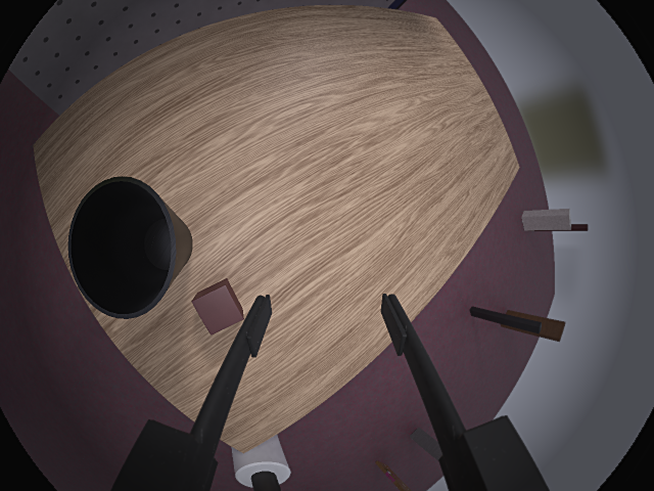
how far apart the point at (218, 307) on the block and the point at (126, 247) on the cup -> 10.4 cm
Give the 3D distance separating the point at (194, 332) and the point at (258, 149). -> 21.5 cm
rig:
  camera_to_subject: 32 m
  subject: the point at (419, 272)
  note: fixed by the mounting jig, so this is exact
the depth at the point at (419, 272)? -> Roughly 32.4 cm. The 32 m figure must have the wrong number or unit.
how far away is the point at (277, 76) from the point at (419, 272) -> 34.4 cm
